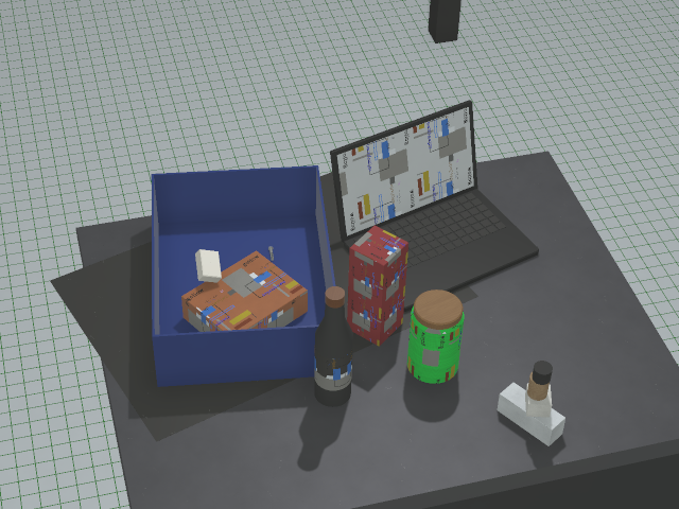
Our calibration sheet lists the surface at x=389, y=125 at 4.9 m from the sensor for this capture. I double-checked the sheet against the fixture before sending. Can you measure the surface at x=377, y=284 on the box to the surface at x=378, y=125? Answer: 2.31 m
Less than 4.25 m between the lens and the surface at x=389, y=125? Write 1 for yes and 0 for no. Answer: 0
